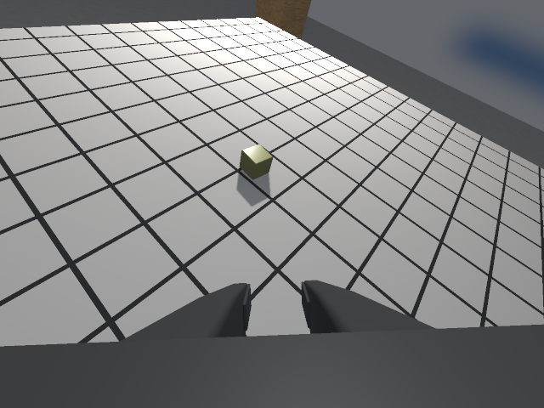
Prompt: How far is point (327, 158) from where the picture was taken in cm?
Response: around 26.6 cm

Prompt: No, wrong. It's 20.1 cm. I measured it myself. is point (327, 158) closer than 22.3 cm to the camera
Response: yep

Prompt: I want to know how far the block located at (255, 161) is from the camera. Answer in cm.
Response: around 15.4 cm

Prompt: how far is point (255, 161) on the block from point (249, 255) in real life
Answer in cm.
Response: around 6.3 cm

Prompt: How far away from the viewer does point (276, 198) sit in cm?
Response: around 16 cm

